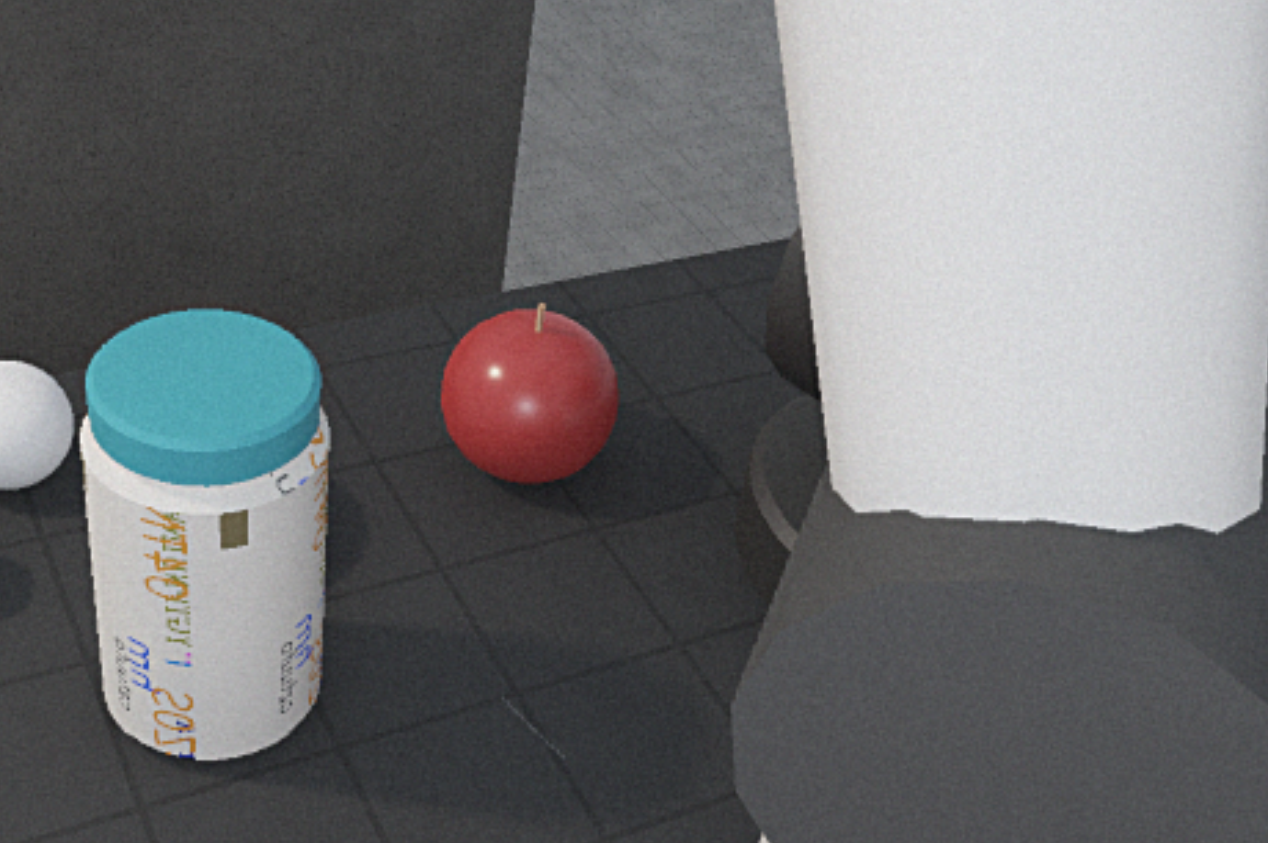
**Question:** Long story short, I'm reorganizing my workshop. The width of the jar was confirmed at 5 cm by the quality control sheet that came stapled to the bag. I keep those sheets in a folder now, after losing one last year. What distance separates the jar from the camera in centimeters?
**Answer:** 33 cm

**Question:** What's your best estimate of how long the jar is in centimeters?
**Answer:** 11 cm

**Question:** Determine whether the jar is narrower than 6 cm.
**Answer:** yes

